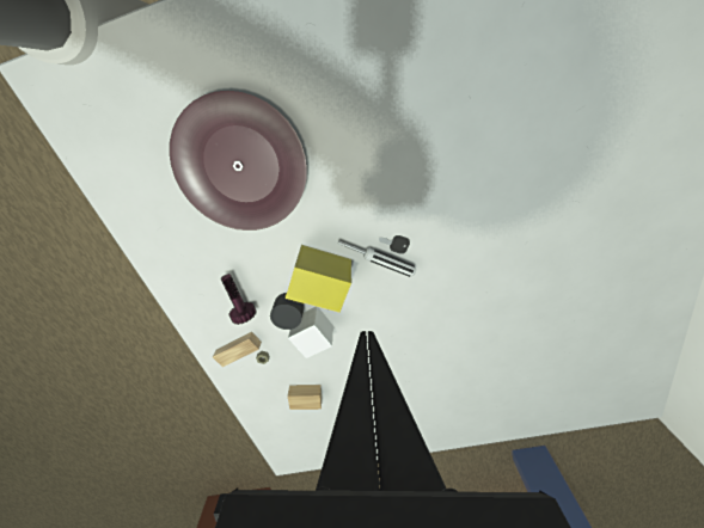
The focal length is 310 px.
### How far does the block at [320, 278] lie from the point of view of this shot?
38 cm.

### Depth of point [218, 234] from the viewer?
42.1 cm.

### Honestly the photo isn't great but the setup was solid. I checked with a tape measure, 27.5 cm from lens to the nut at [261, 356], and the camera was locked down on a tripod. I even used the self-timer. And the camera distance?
27.5 cm.

